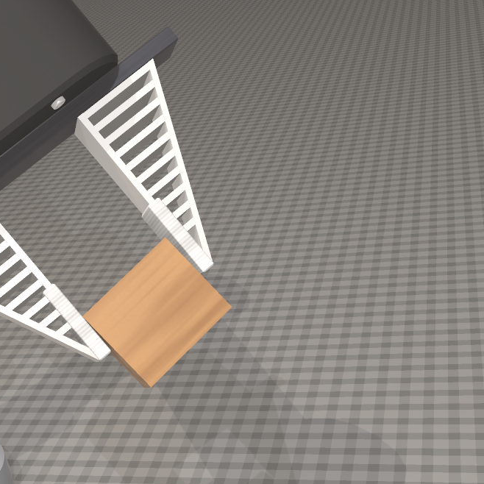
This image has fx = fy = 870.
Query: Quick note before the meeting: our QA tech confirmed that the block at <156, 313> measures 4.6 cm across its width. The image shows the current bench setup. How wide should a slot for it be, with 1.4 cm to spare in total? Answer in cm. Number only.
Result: 6
